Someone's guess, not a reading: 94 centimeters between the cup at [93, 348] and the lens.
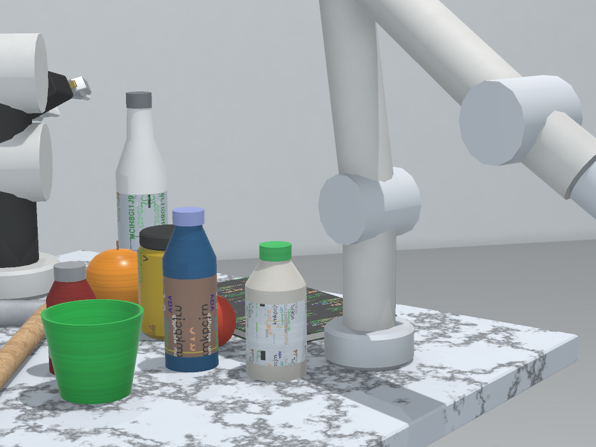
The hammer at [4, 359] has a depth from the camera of 122 centimeters.
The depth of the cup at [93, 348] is 115 centimeters.
